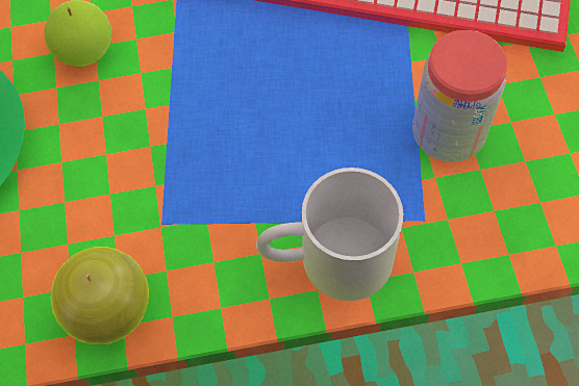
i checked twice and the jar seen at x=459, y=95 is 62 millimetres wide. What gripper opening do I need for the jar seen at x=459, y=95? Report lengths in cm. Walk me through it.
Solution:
True size = 6.2 cm (your figure)
So the width is 6.2 cm.
